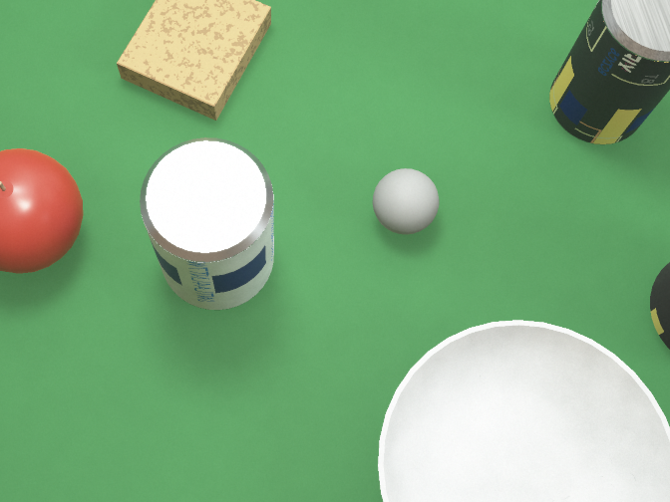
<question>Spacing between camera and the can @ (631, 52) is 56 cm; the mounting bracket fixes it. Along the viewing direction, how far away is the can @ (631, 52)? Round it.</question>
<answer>56 cm</answer>
